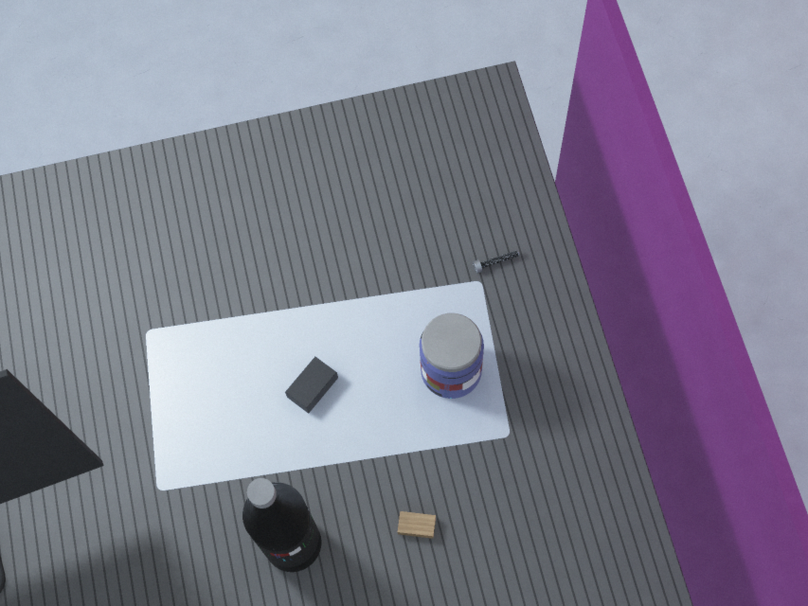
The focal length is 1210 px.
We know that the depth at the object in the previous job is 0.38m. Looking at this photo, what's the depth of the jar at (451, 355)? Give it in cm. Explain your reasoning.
Actual span ~ 8.1 cm
Edges: (420, 355), (482, 355)
Span in pixels = 482 - 420 = 62 px
Distance = focal length * actual span / span in pixels = 1210 * 8.1 / 62 = 158.1 cm
